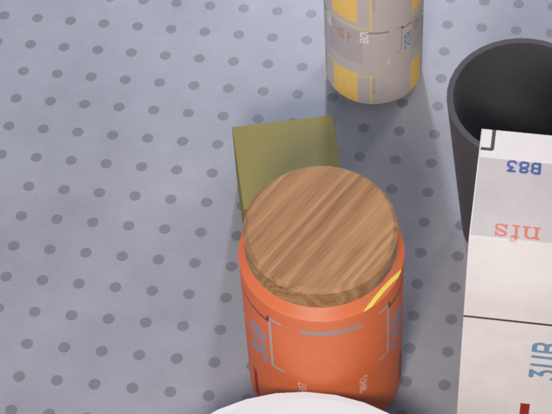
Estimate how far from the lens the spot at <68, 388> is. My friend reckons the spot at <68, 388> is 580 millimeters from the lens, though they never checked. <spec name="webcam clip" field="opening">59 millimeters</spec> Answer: It's roughly 1023 millimeters from the lens.
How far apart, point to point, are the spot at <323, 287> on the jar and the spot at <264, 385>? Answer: It comes to 105 millimeters.
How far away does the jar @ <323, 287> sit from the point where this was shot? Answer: Estimated at 896 millimeters.
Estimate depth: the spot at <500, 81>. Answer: Depth: 1018 millimeters.
